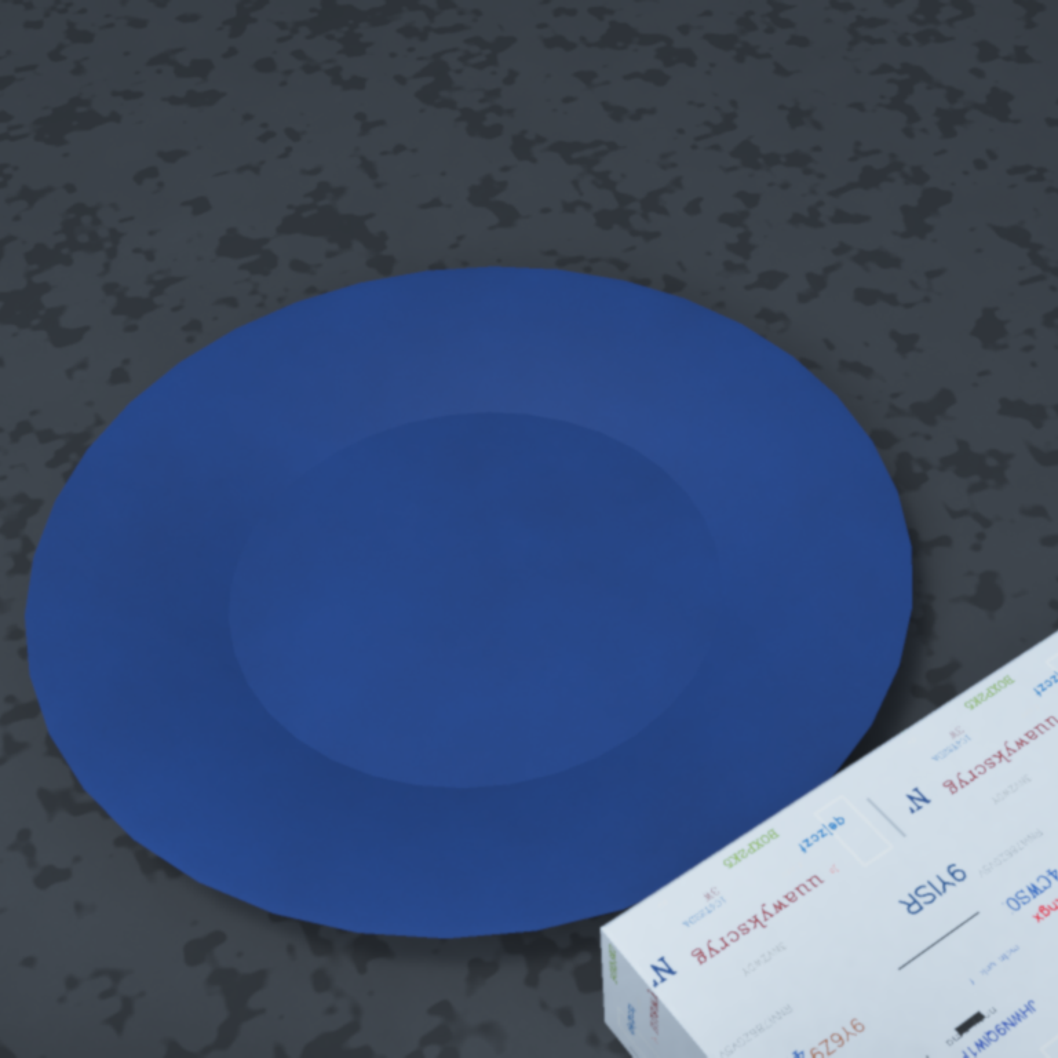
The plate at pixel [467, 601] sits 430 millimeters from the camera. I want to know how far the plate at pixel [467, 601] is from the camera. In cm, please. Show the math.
Distance ≈ 43.0 cm (from the question)
So the depth is 43.0 cm.
